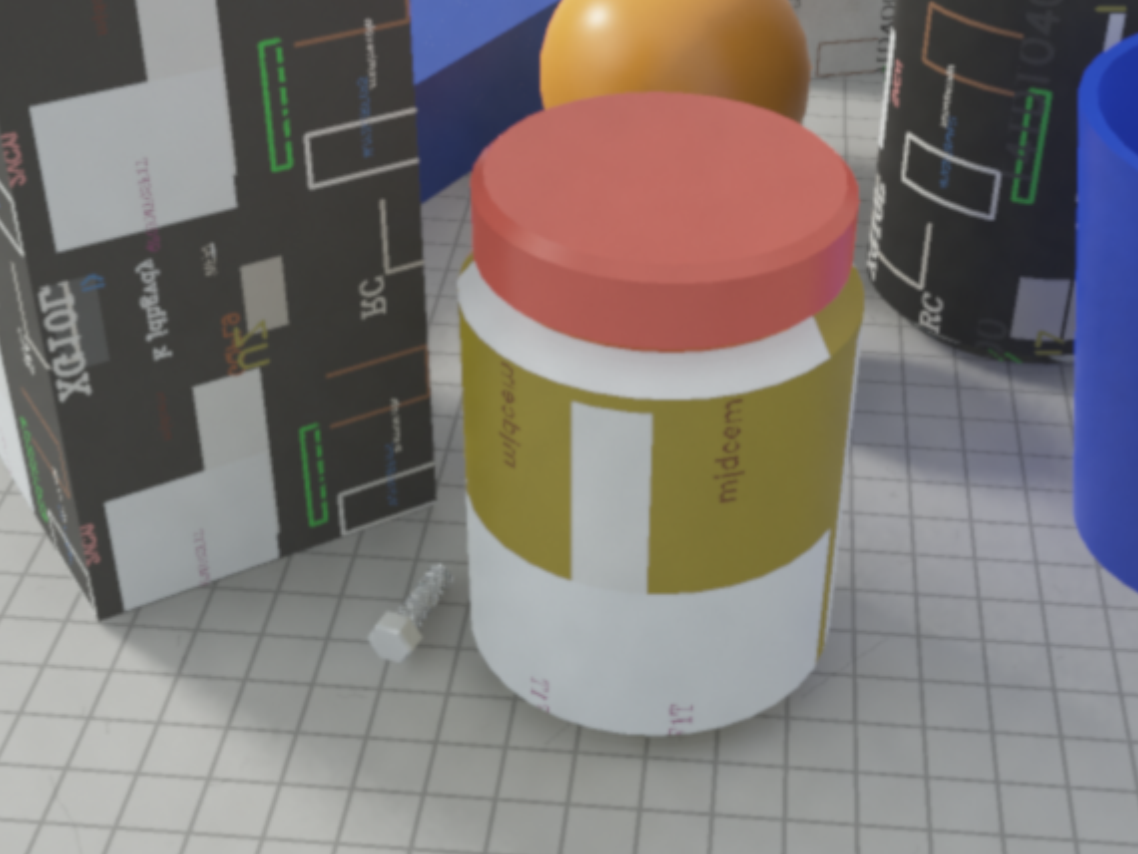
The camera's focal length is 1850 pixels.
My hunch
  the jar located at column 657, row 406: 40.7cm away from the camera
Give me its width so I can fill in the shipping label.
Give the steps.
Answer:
Distance from the camera ≈ 29.3 cm
Edges: (464, 414), (851, 414)
Size in the image = 851 − 464 = 387 px
Physical size = distance from the camera × size in the image ÷ focal length = 29.3 × 387 ÷ 1850 = 6.1 cm
